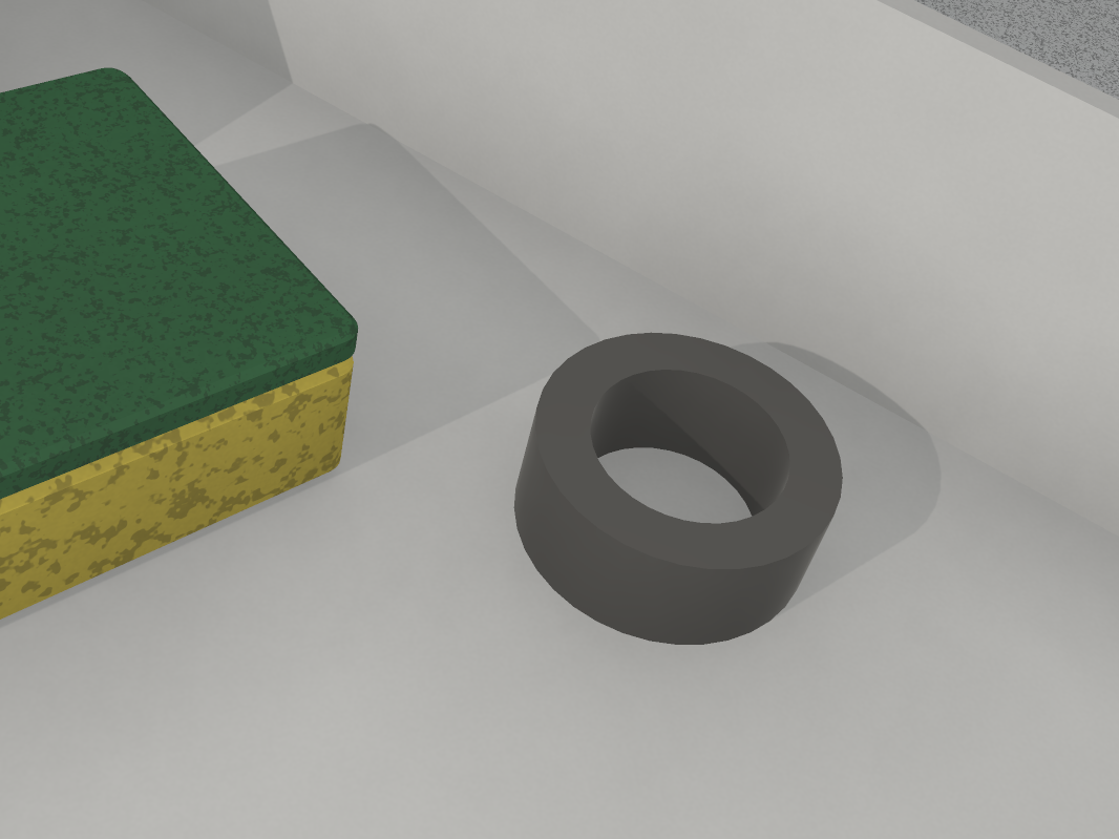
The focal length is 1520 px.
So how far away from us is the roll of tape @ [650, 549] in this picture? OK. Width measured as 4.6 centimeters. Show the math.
Real size ≈ 4.6 cm (from the question)
Endpoints: (528, 440), (821, 538)
Size in the image = √((821 - 528)² + (538 - 440)²) = 309 px
Distance = focal length × real size / size in the image = 1520 × 4.6 / 309 = 22.6 cm
